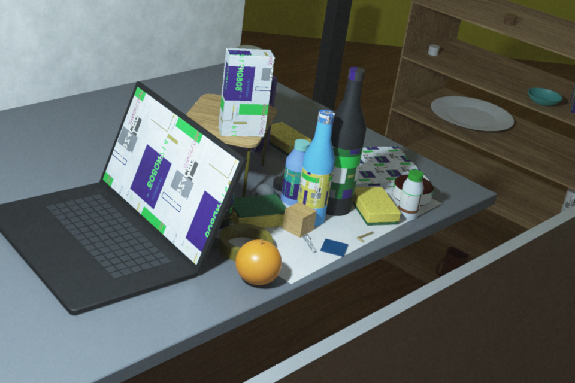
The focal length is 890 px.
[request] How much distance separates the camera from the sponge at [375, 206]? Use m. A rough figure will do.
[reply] Around 1.8 meters
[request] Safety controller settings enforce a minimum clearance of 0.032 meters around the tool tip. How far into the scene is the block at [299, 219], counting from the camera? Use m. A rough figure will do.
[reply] Around 1.7 meters
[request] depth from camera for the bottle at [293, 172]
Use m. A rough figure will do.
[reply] Around 1.8 meters
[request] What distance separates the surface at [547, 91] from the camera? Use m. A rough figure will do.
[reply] Around 2.6 meters
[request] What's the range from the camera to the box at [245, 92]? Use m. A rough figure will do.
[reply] Around 1.7 meters
